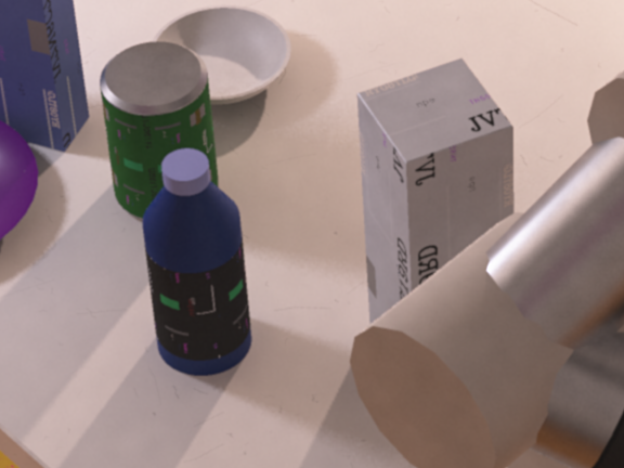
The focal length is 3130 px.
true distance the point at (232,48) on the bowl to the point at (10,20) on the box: 21 centimetres.
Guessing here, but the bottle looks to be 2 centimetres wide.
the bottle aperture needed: 6 centimetres.
